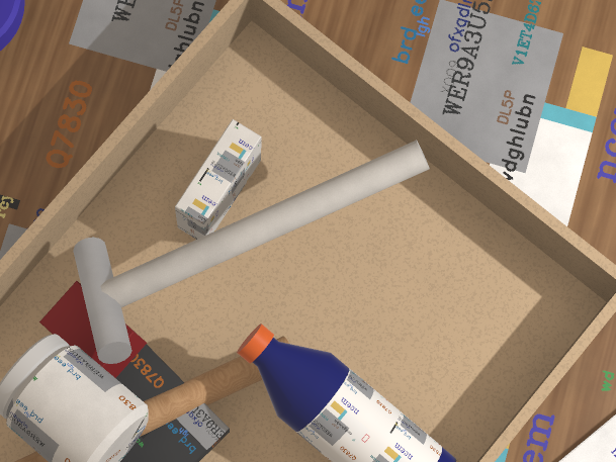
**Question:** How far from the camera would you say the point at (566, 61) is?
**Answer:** Roughly 168 centimeters

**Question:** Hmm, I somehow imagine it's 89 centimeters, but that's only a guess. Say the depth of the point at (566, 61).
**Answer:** Roughly 168 centimeters

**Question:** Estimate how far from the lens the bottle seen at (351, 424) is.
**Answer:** Roughly 152 centimeters

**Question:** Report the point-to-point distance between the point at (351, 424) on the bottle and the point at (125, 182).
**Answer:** Roughly 29 centimeters

